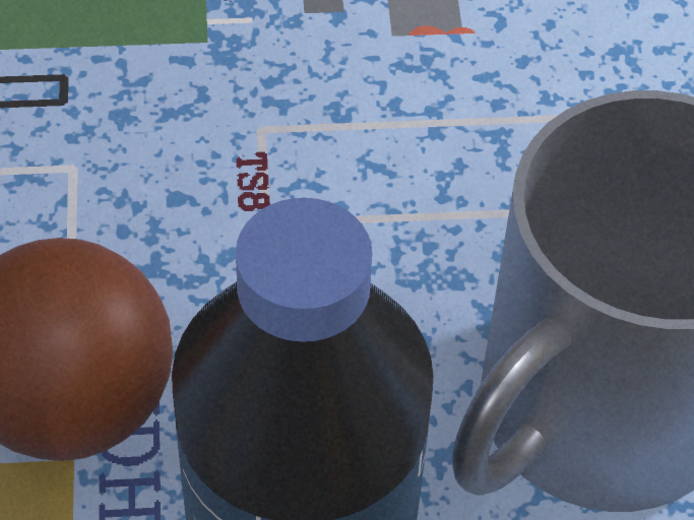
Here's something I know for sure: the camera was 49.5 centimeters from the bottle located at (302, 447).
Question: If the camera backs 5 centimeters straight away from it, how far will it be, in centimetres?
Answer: 54.5

